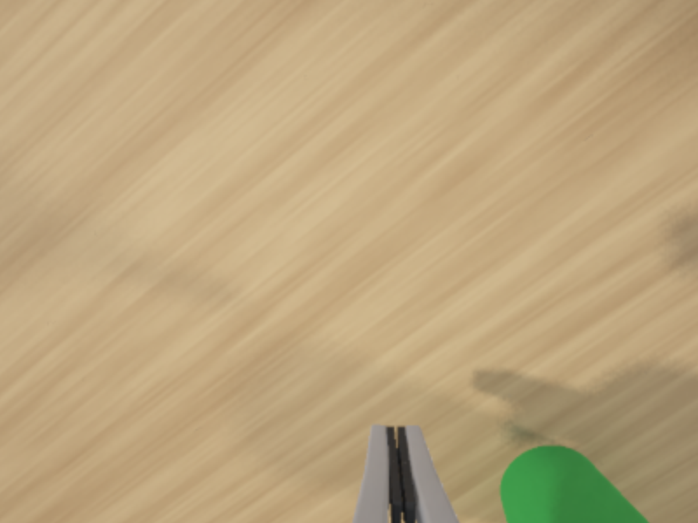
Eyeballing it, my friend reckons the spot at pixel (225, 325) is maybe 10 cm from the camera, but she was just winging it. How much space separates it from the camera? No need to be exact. 21 cm.
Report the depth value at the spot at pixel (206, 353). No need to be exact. 22 cm, roughly.
